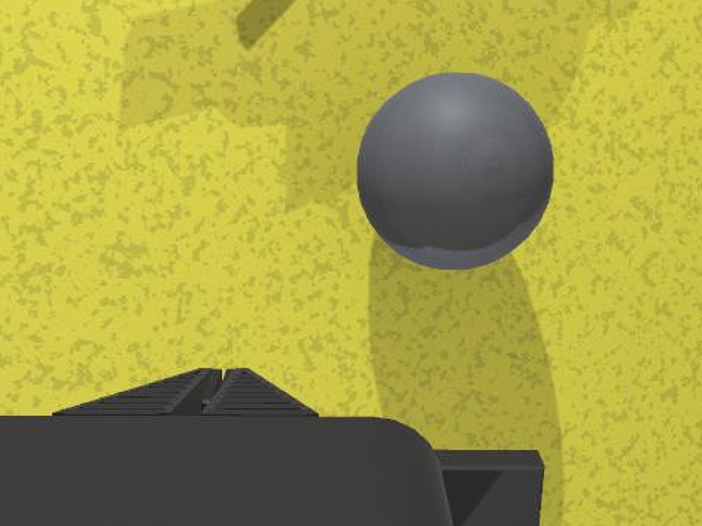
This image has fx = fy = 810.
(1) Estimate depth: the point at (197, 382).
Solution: It's about 6.2 in away.
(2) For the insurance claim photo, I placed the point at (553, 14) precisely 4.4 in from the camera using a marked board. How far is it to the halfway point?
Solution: That would be 2.2 in.
